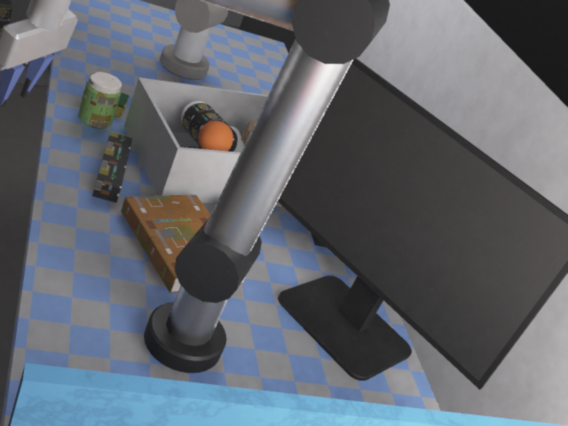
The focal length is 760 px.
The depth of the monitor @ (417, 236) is 120.7 cm.
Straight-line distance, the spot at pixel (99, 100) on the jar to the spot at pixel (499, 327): 89.4 cm.
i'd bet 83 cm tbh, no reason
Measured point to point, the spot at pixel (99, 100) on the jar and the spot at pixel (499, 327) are 89.4 cm apart.
